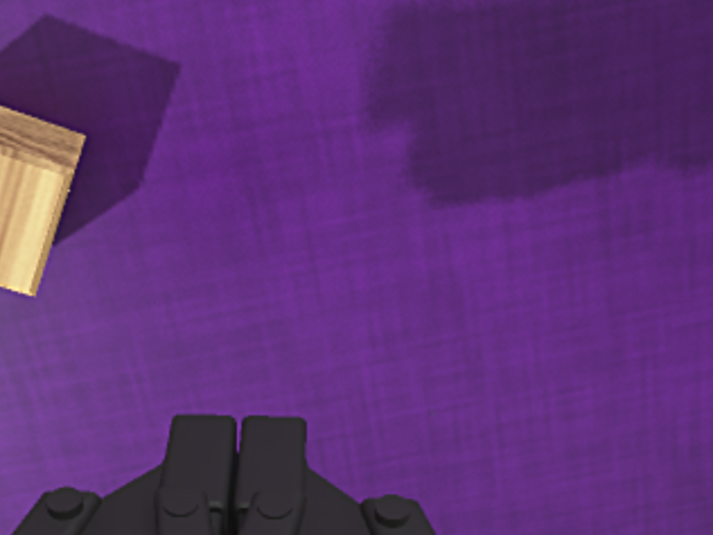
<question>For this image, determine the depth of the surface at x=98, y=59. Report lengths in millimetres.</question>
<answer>186</answer>
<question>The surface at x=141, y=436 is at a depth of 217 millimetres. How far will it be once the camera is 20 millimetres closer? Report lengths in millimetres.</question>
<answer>197</answer>
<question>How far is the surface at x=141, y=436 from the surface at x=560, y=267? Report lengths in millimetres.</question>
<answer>96</answer>
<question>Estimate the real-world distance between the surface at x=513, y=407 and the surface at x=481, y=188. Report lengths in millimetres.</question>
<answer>52</answer>
